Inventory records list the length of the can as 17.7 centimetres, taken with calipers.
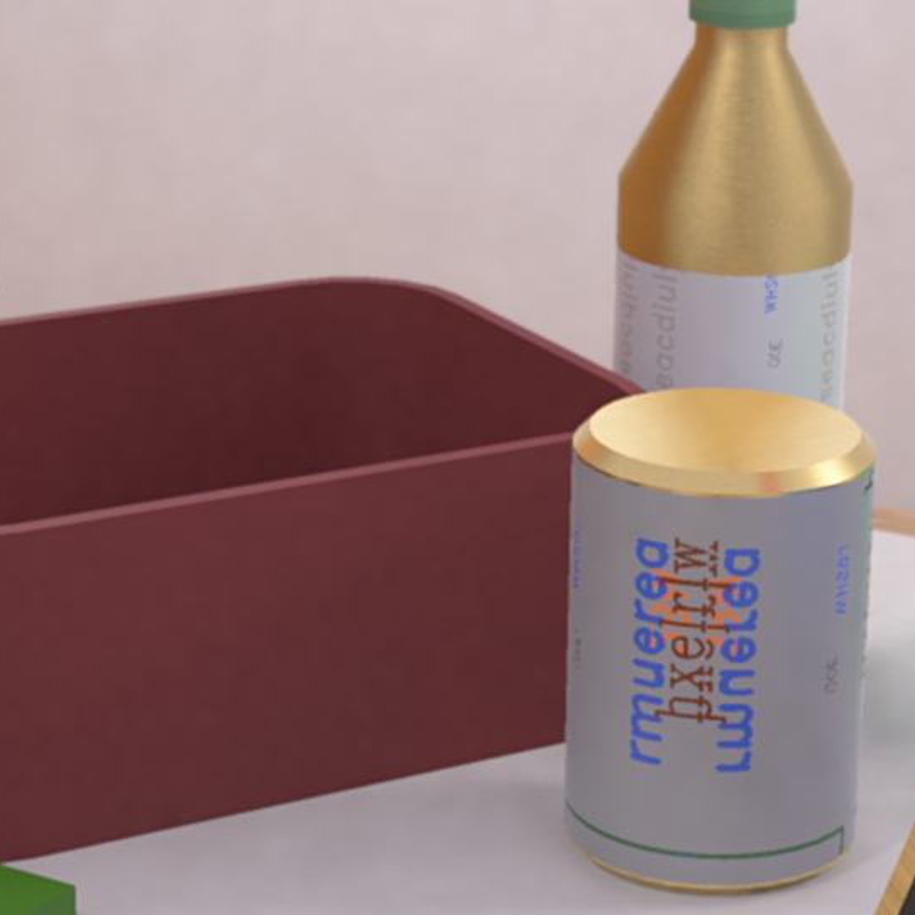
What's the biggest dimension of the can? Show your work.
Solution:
Real size = 17.7 cm, as given
There's nothing to calculate: the length is 17.7 cm.
